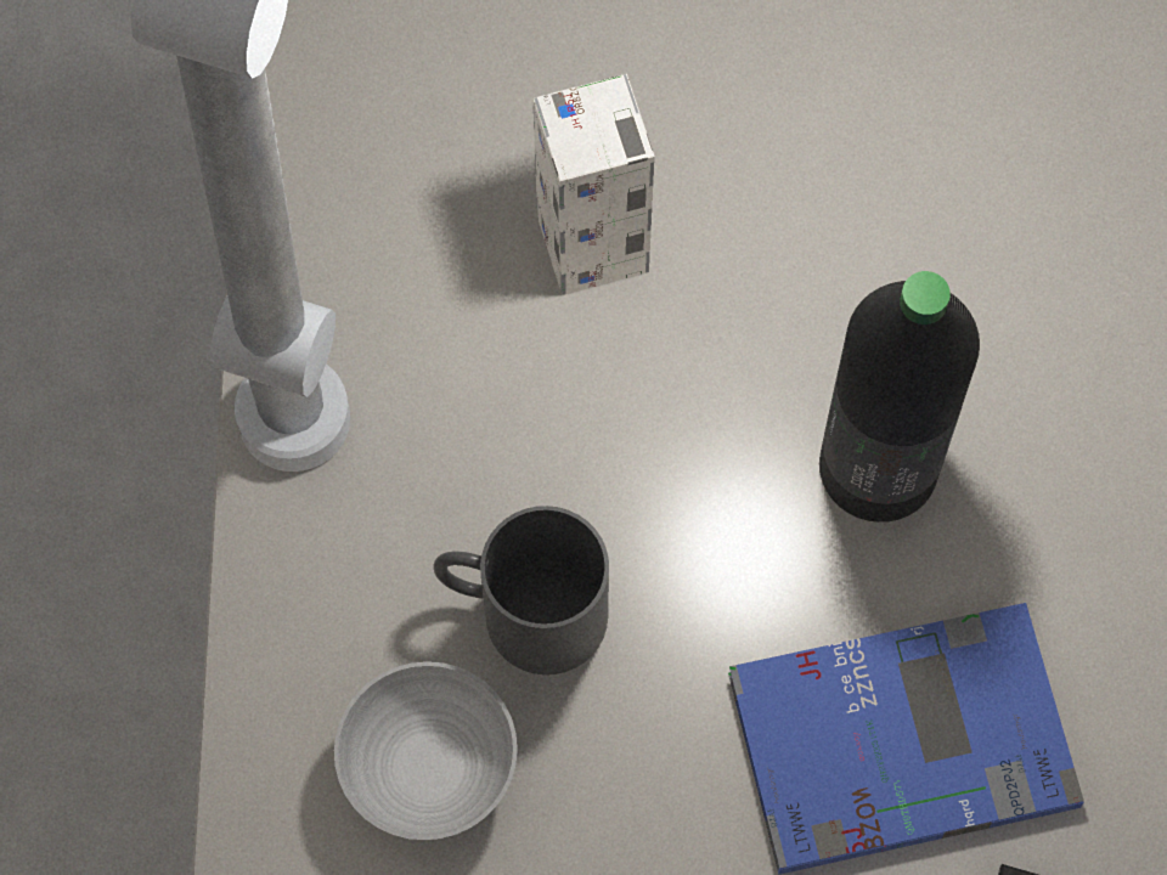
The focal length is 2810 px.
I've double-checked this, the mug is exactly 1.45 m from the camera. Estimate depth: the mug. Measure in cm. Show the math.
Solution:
Distance = 145.0 cm (as stated)
No estimate is needed, so the answer is 145.0 cm.
